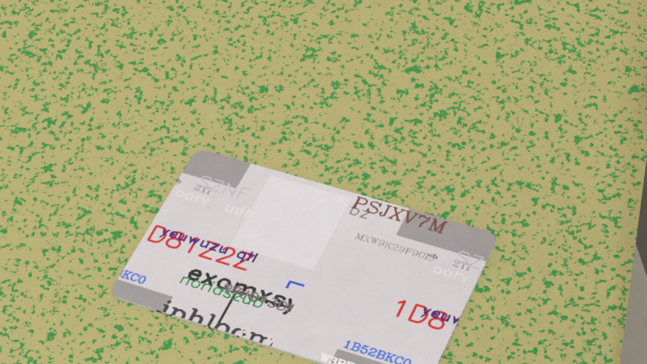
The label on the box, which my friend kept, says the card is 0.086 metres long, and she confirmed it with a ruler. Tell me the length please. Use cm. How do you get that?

True size = 8.6 cm (given)
No estimate is needed, so the answer is 8.6 cm.
